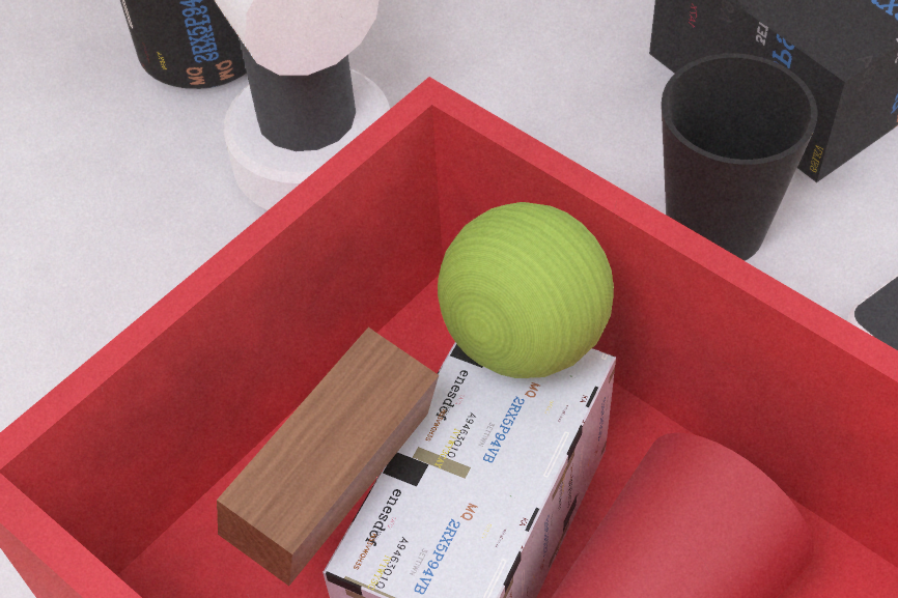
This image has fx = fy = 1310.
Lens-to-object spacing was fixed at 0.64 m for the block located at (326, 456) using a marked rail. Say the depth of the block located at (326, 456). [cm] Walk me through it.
Depth = 64.0 cm (from the question)
Answer: 64.0 cm
